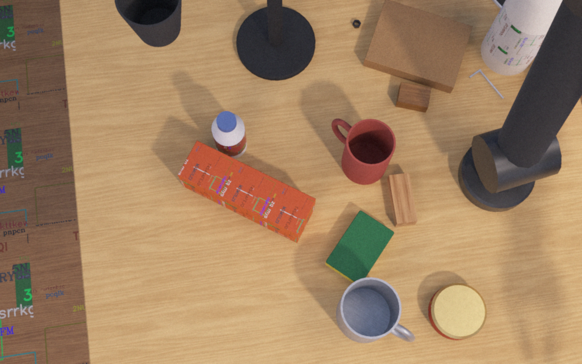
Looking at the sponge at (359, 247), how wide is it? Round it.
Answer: Around 6 cm, I'd say.
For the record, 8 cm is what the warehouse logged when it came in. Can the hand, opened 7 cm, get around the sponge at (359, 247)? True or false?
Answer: False
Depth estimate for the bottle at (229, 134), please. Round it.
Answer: The camera is 146 cm from the bottle at (229, 134).
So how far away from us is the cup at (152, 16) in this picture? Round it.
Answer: The depth is 130 cm.
